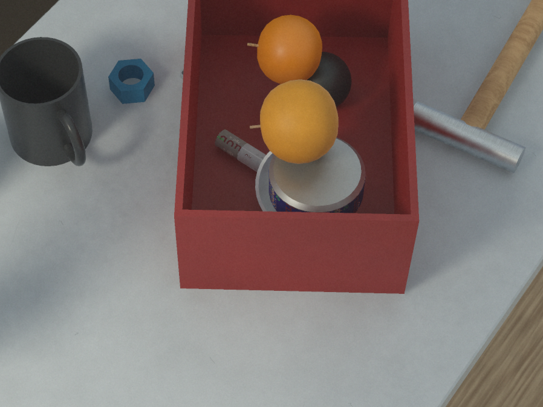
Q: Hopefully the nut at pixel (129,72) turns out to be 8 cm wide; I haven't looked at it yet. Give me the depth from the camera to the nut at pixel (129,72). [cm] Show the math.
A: True size: about 4.4 cm
Opposite edges: (108, 83), (154, 79)
Apparent size = sqrt((154 - 108)^2 + (83 - 79)^2) = 46 px
Focal length: about 1330 px
Depth = focal length * true size / apparent size = 1330 * 4.4 / 46 = 127.2 cm
